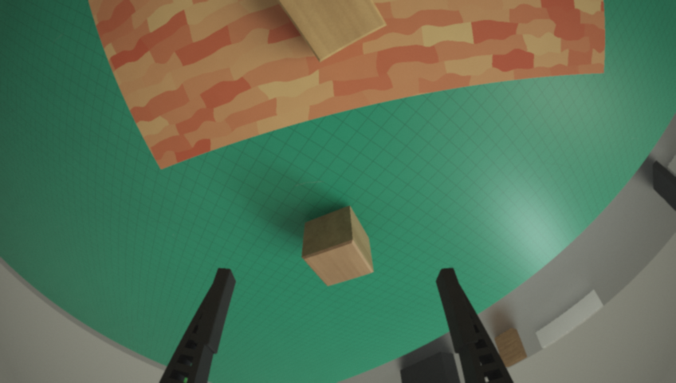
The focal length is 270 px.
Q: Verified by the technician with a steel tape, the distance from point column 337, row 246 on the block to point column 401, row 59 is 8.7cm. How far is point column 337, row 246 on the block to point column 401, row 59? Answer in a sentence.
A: A straight line from point column 337, row 246 on the block to point column 401, row 59 would be 8.7cm long.
